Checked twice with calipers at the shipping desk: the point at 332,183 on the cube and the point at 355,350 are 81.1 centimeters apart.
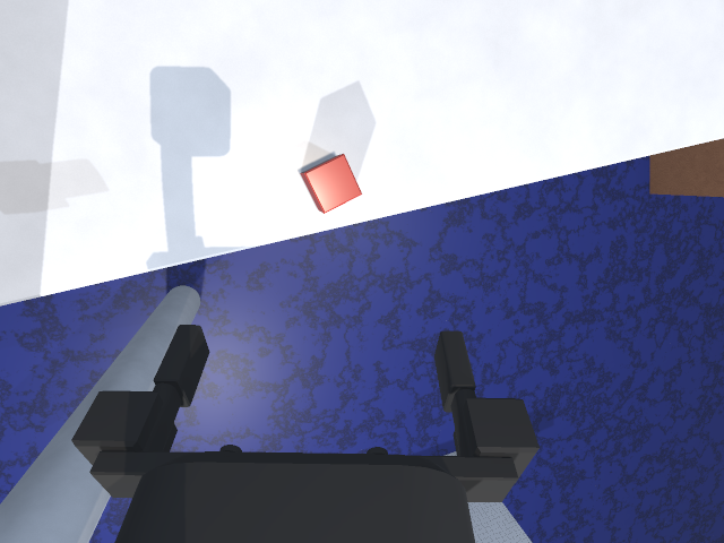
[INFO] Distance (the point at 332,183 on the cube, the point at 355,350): 81.1 centimeters
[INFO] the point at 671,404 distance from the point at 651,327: 31.3 centimeters
